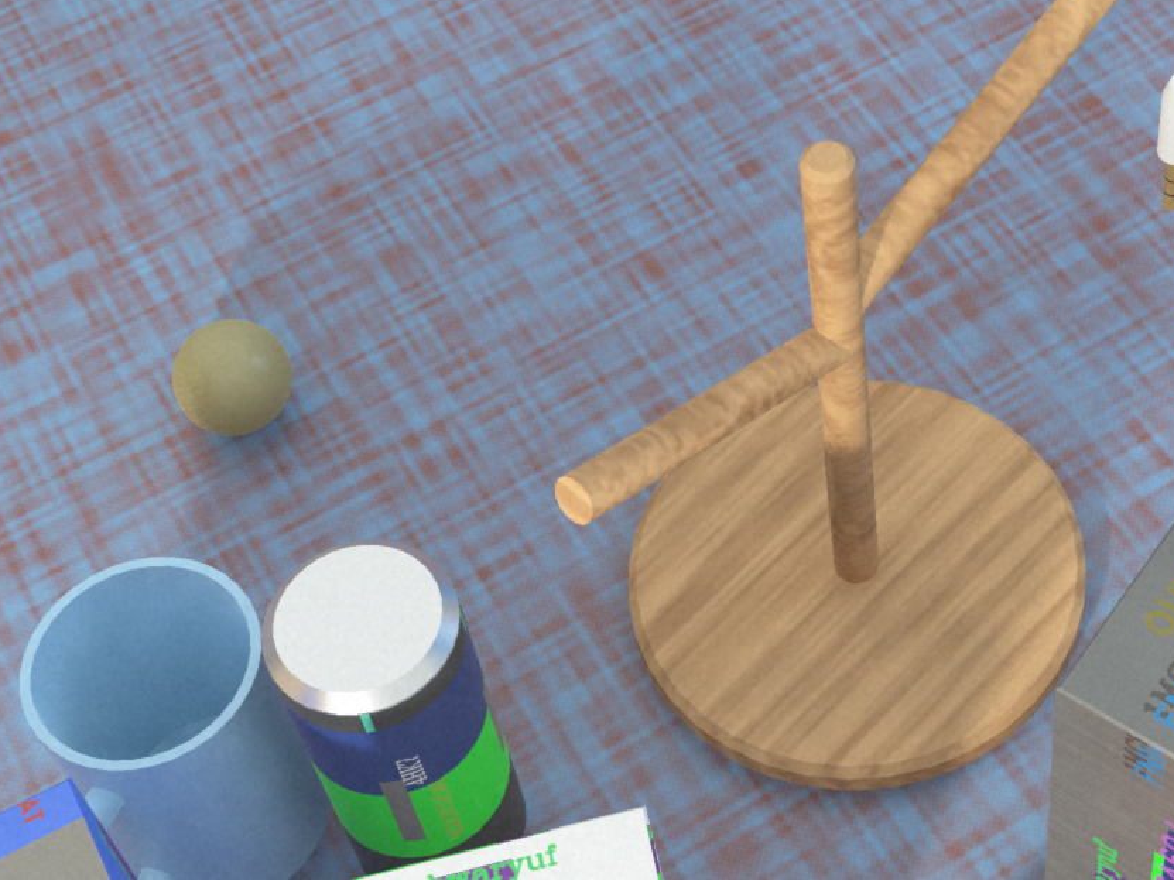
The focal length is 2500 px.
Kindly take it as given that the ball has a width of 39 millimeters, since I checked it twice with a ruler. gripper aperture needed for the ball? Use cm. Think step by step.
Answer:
Actual size ≈ 3.9 cm (your figure)
There's nothing to calculate: the width is 3.9 cm.
